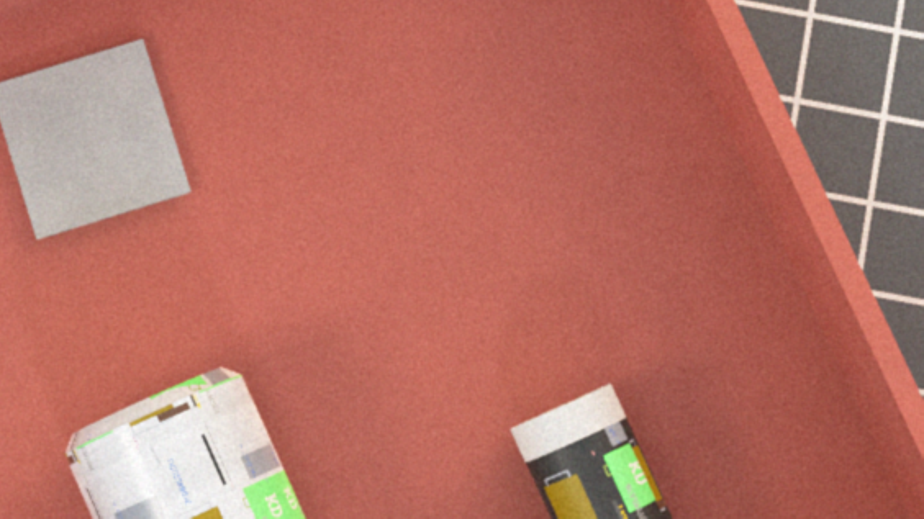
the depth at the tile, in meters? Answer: 1.7 metres
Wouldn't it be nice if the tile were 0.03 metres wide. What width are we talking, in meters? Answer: 0.07 metres
